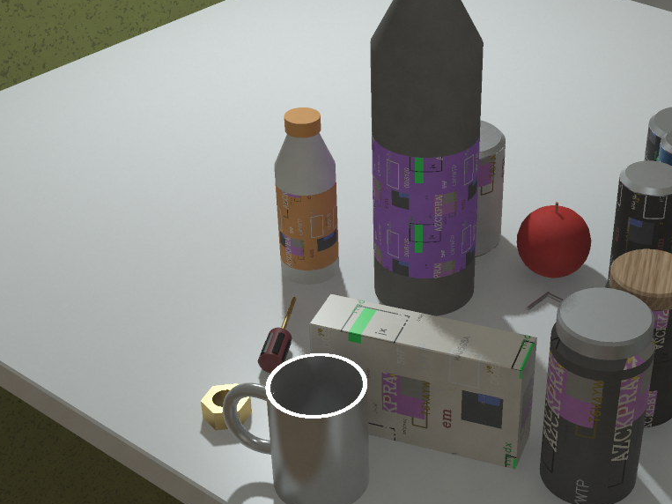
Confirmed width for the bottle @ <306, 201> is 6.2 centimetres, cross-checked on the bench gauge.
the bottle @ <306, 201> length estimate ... 19.8 centimetres.
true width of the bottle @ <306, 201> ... 6.2 centimetres.
